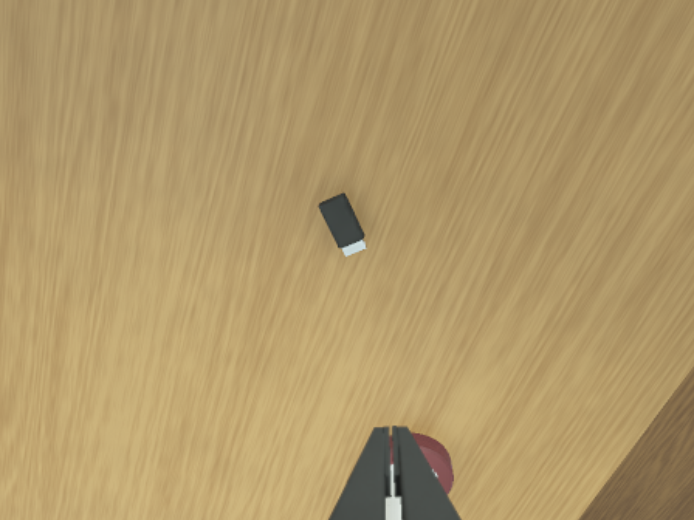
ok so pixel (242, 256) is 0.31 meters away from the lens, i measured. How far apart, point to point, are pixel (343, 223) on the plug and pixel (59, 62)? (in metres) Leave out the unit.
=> 0.182
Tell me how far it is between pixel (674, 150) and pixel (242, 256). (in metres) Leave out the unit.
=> 0.275
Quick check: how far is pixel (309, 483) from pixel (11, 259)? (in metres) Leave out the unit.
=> 0.272
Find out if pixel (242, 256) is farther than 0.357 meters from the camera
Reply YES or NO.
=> NO.
